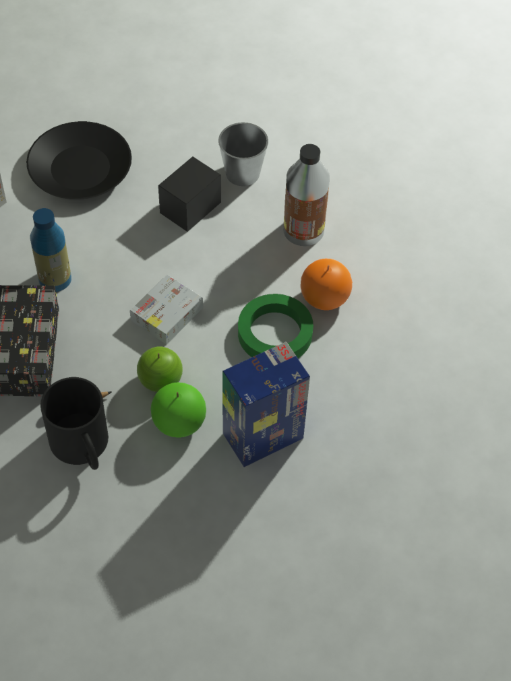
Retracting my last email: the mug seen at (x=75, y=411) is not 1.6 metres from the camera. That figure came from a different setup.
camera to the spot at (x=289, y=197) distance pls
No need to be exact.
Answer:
Its depth is about 1.9 metres.
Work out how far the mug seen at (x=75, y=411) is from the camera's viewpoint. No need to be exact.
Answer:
Around 1.8 metres.
